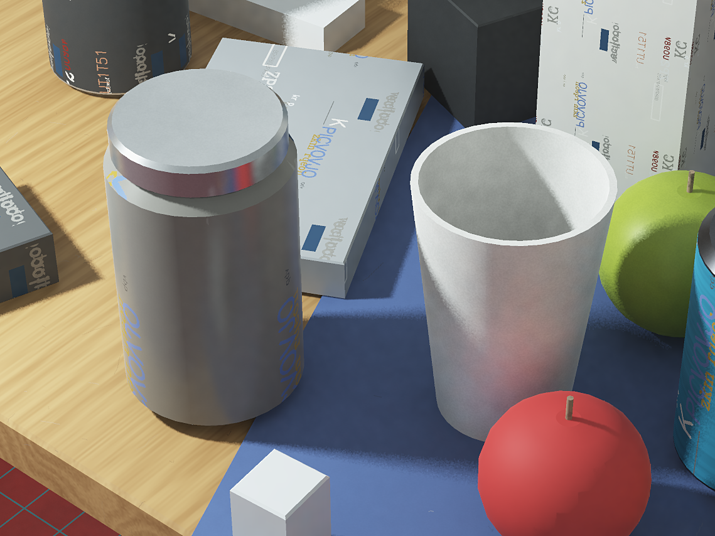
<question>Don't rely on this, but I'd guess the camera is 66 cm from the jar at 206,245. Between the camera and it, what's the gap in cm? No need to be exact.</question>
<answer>77</answer>
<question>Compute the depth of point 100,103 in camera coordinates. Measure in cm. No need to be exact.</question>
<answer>102</answer>
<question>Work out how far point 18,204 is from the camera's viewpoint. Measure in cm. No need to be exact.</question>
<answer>91</answer>
